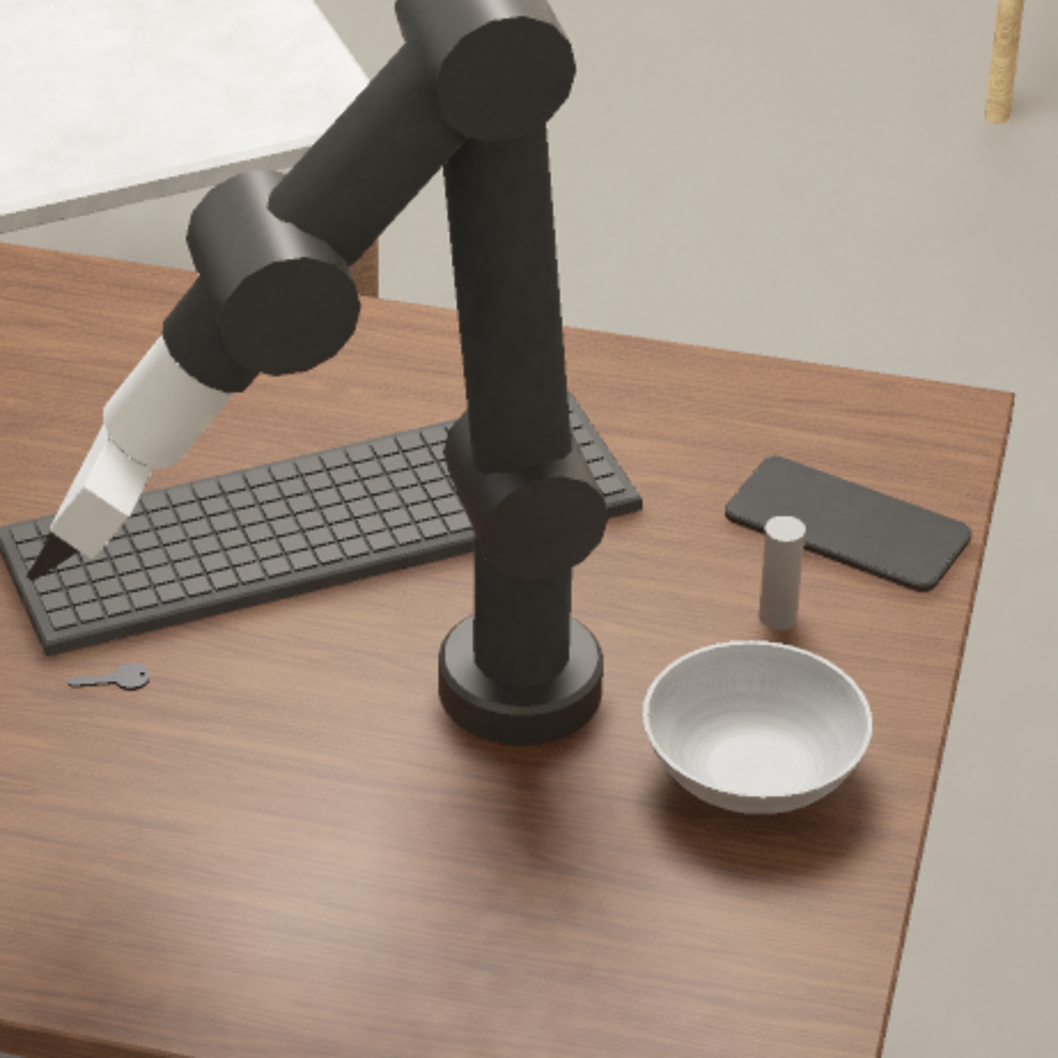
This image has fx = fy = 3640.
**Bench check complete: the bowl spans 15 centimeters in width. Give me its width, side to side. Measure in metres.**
0.15

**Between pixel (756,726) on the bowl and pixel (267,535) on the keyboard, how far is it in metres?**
0.39

